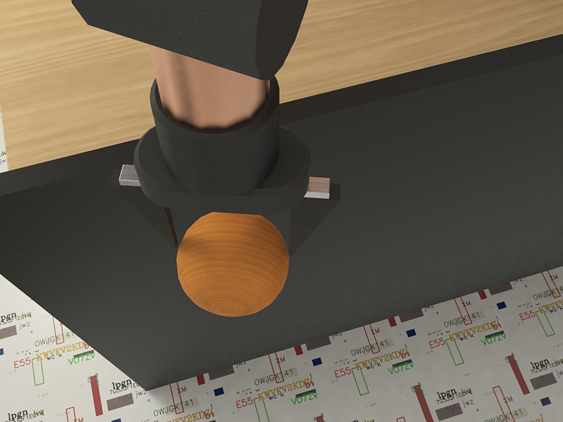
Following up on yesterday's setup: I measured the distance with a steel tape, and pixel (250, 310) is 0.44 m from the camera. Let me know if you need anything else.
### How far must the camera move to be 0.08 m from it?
0.36 m

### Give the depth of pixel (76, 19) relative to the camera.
0.742 m

